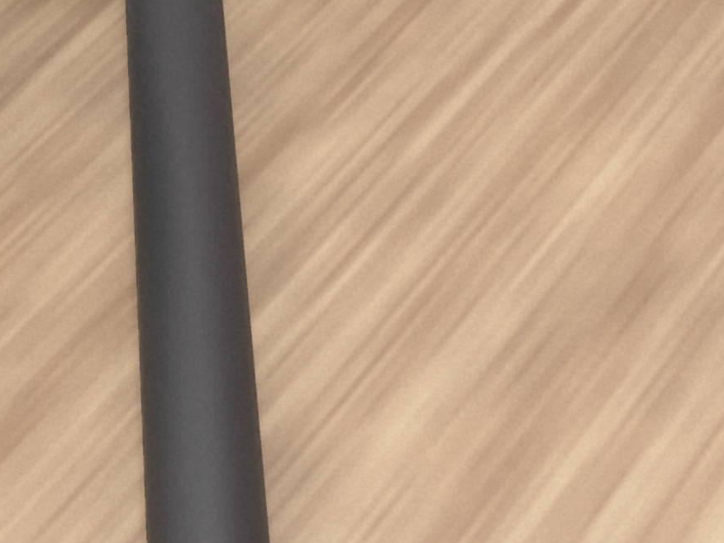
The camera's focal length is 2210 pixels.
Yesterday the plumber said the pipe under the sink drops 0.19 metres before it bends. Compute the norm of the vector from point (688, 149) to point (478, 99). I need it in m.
0.055 metres

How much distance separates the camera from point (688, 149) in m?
0.543 metres

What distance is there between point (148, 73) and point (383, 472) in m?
0.122 metres

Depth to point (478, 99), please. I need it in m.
0.559 metres

